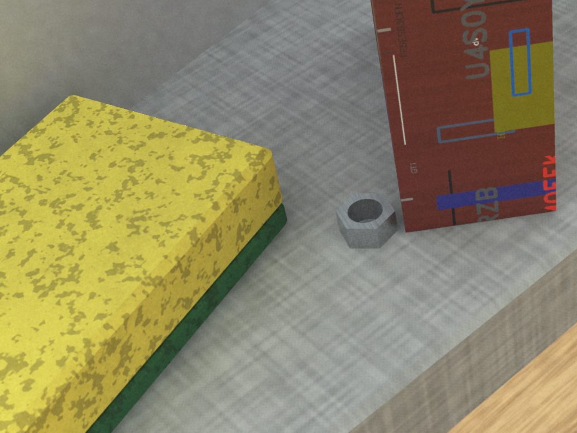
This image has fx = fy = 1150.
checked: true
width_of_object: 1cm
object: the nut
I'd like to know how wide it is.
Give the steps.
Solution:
Real span: about 1.0 cm (as stated)
No estimate is needed, so the answer is 1.0 cm.
